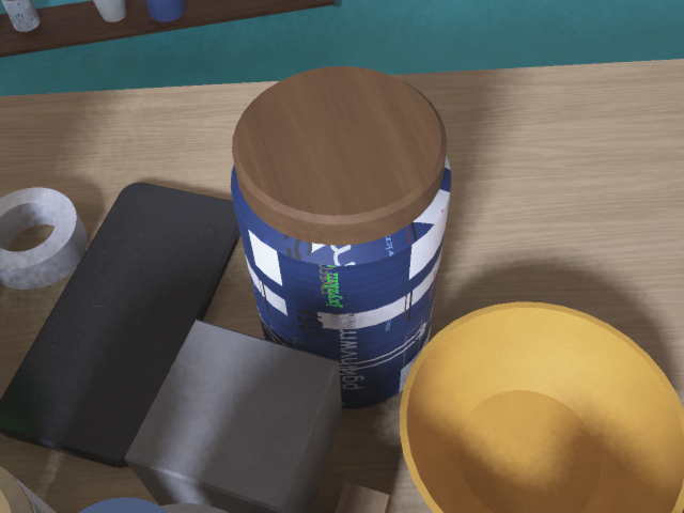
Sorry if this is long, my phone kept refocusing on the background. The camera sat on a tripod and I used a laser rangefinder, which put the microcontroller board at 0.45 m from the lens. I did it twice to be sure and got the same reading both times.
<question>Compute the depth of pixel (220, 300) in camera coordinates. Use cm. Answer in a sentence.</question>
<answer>It's roughly 38.1 cm from the lens.</answer>
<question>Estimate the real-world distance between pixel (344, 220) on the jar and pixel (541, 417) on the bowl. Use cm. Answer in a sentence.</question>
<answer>It comes to 16.2 cm.</answer>
